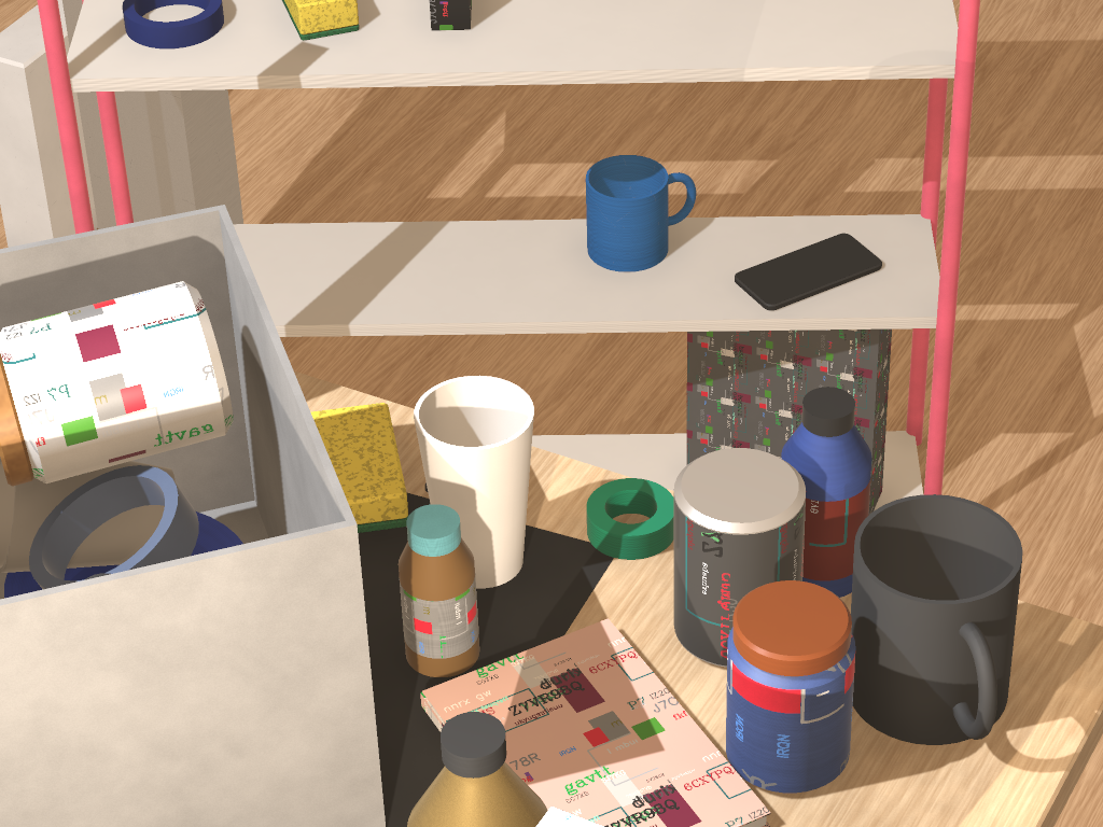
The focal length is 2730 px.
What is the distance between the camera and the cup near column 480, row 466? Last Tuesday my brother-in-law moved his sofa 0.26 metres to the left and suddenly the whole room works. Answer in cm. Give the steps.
True span ≈ 5.9 cm
Endpoints: (427, 481), (528, 481)
Span in the image = 528 - 427 = 101 px
Distance = focal length · true span / span in the image = 2730 · 5.9 / 101 = 159.5 cm
